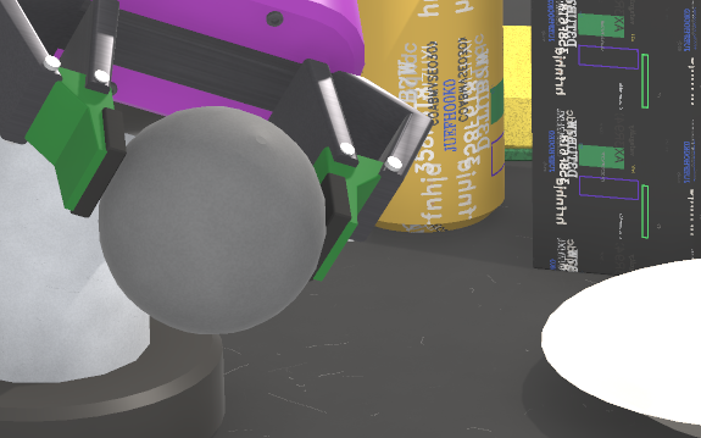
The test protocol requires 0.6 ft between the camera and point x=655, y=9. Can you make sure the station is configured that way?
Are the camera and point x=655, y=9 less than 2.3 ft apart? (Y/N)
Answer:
N.
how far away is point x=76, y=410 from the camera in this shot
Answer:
Relative to the camera, point x=76, y=410 sits at a depth of 6.1 ft.
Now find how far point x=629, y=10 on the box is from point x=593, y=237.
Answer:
Taking depth into account, point x=629, y=10 on the box and point x=593, y=237 are 0.3 ft apart.
